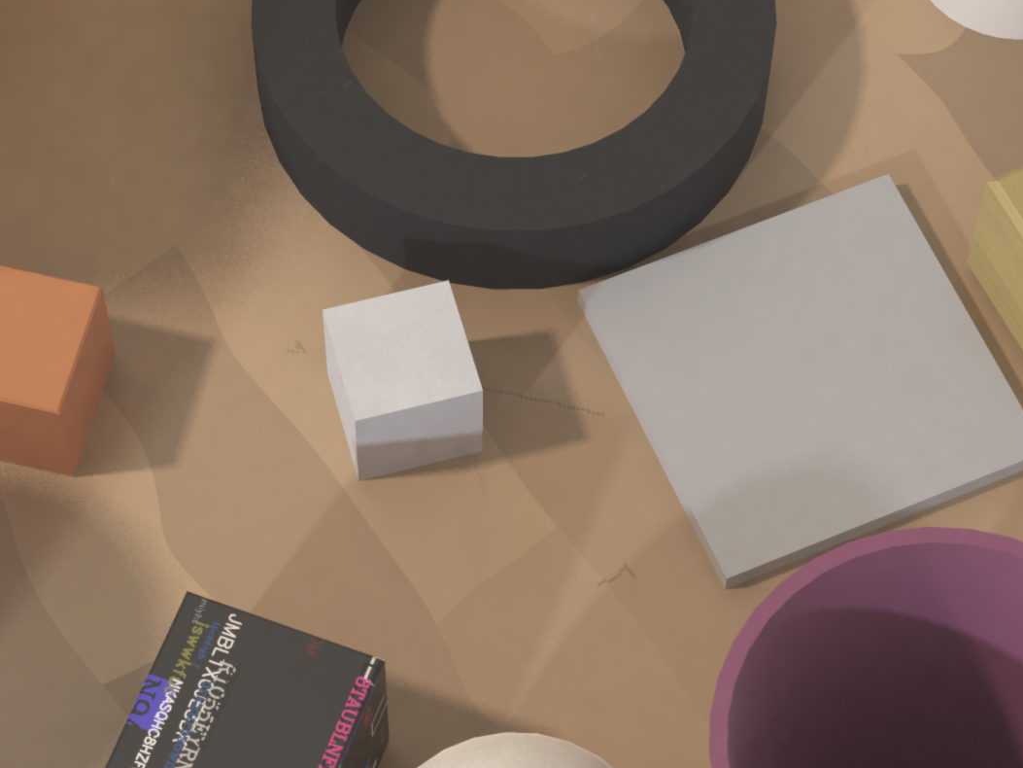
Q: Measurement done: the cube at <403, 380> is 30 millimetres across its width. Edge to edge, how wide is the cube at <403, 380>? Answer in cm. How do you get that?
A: Actual size = 3.0 cm (from the question)
No estimate is needed, so the answer is 3.0 cm.
